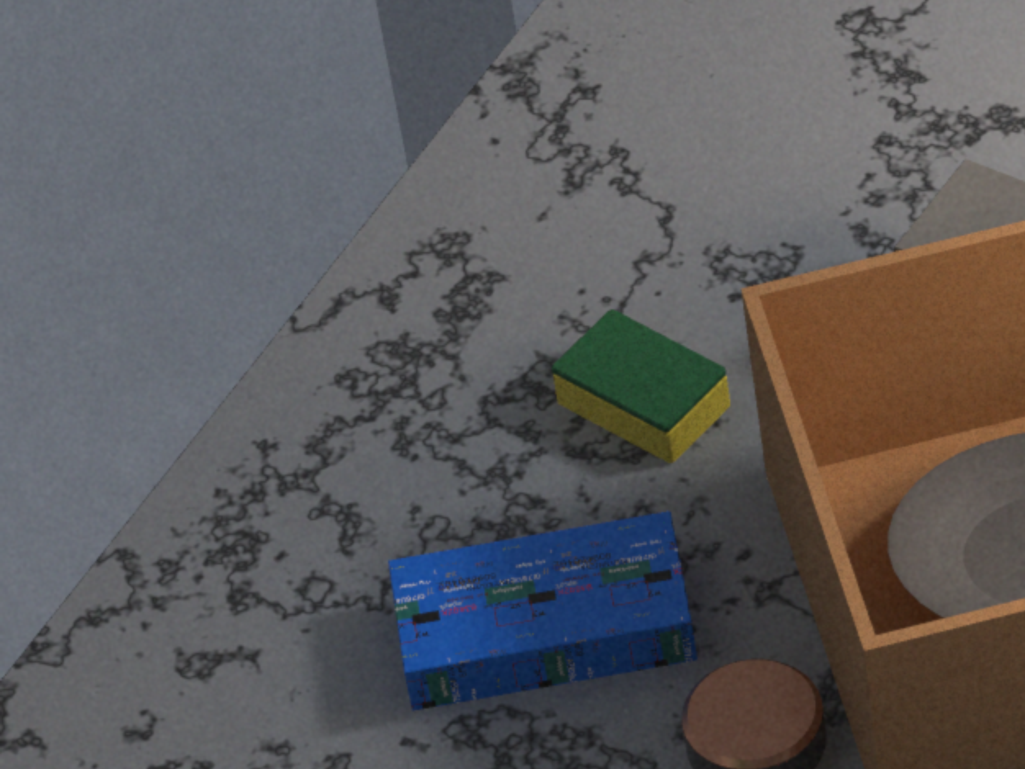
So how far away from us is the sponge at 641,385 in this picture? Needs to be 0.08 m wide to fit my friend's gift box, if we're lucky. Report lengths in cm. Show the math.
True size ~ 7.0 cm
Opposite edges: (616, 432), (666, 337)
Apparent size = sqrt((666 - 616)**2 + (432 - 337)**2) = 107 px
Focal length ~ 5760 px
Depth = focal length * true size / apparent size = 5760 * 7.0 / 107 = 376.8 cm
